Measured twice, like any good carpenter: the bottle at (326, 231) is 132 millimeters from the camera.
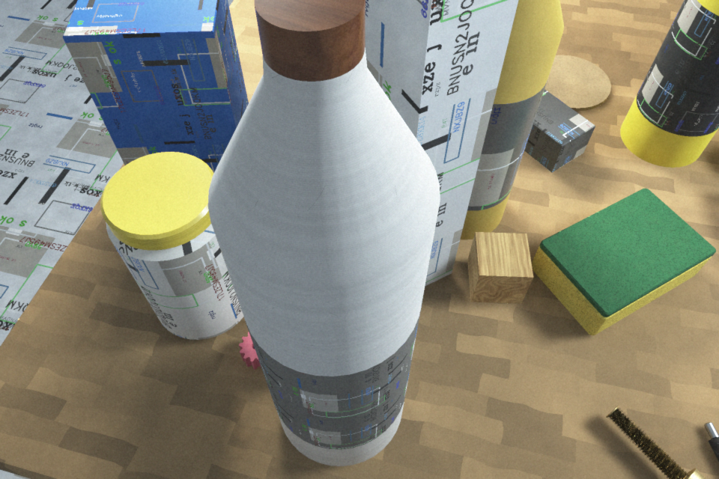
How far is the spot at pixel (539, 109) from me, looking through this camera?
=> Approx. 381 millimeters
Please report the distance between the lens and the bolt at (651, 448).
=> Approx. 268 millimeters
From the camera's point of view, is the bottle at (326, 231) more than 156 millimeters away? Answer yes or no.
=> No
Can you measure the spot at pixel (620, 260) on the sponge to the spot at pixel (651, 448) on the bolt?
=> Approx. 97 millimeters
